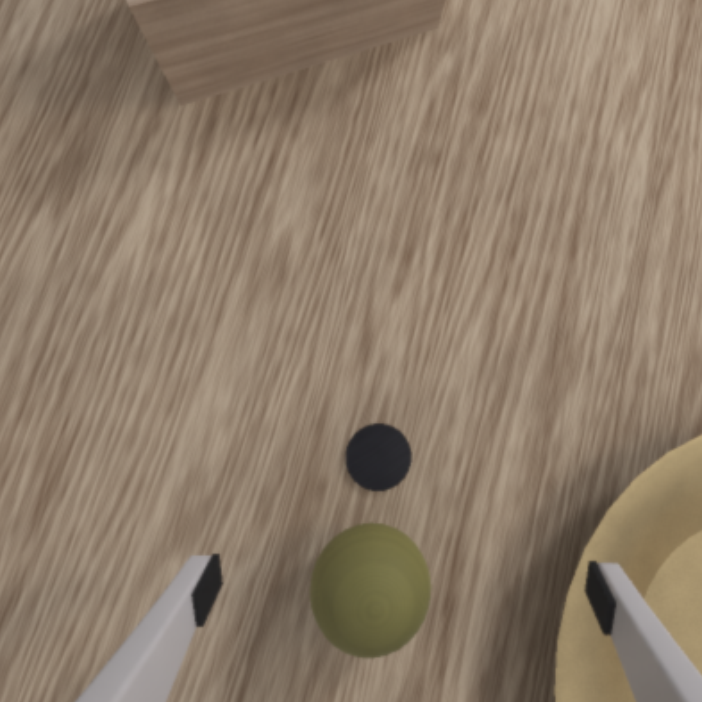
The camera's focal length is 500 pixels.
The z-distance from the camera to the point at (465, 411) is 19.6 cm.
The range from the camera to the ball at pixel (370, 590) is 15 cm.
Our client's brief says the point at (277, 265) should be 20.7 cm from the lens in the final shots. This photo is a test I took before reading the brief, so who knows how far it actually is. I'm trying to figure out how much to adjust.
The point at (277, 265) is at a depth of 20.1 cm.
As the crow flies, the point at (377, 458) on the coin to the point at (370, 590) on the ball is 5.1 cm.
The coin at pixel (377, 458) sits 19.1 cm from the camera.
